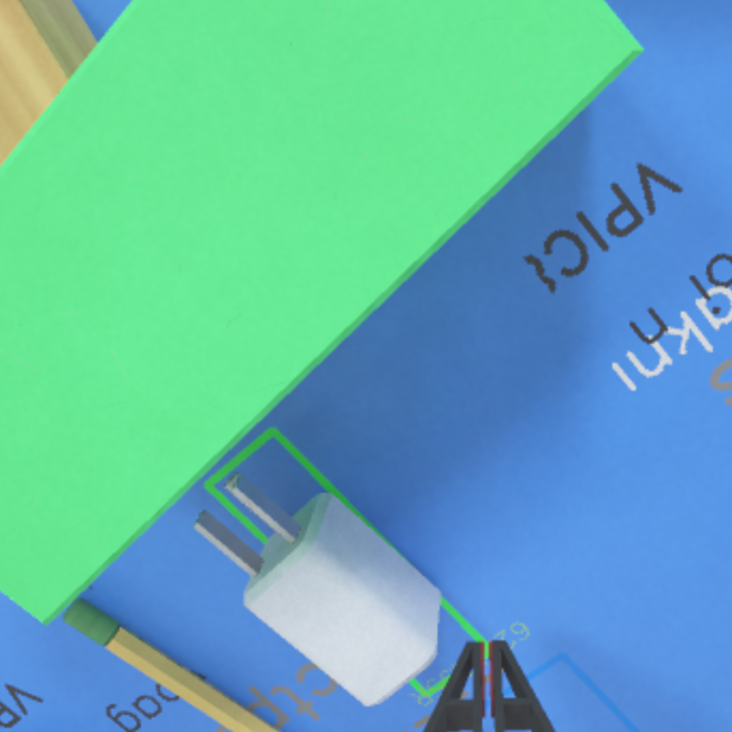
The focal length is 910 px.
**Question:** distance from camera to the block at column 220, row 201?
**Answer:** Approximately 5.2 in

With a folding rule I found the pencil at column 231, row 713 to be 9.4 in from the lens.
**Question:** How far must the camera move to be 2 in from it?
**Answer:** 7.4 in

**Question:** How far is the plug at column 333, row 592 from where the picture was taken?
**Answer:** Approximately 7.7 in

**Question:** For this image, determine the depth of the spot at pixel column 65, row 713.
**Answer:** Approximately 9.9 in

